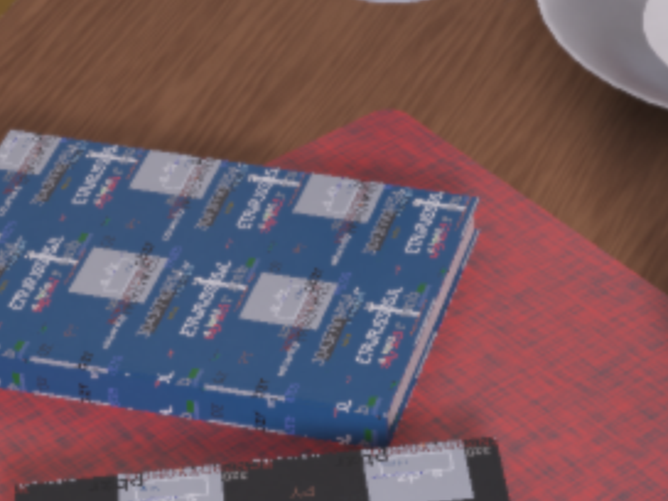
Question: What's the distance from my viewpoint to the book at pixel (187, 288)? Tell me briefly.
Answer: Approximately 101.1 centimetres.

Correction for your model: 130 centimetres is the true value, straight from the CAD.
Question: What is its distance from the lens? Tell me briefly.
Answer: It's 130 centimetres away.

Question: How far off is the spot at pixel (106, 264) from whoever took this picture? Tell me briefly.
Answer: The camera is 131.6 centimetres from the spot at pixel (106, 264).

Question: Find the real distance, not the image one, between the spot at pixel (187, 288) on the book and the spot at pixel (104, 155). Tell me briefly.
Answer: I get 10.8 centimetres.

